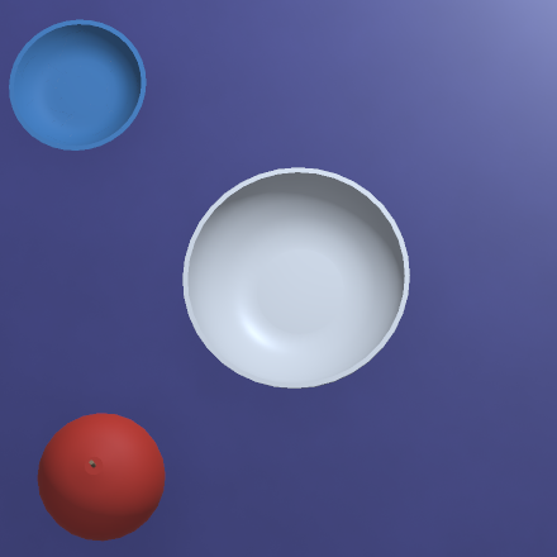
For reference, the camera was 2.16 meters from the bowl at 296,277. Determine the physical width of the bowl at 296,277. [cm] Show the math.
Depth ≈ 216.0 cm (from the question)
Endpoints: (216, 357), (375, 198)
Apparent size = √((375 - 216)² + (357 - 198)²) = 225 px
Focal length ≈ 3120 px
Real size = depth × apparent size / focal length = 216.0 × 225 / 3120 = 15.6 cm
